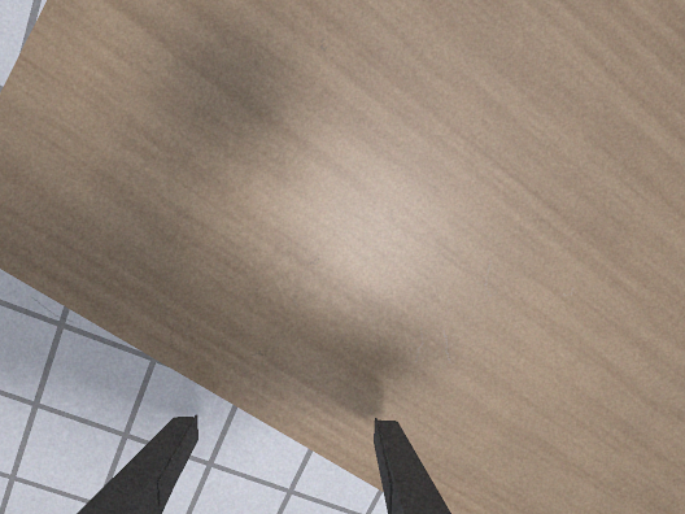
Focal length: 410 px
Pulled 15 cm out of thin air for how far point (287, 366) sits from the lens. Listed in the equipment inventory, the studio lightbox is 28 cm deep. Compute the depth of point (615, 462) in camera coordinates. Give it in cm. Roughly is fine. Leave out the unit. 15
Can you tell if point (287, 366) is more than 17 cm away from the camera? No.
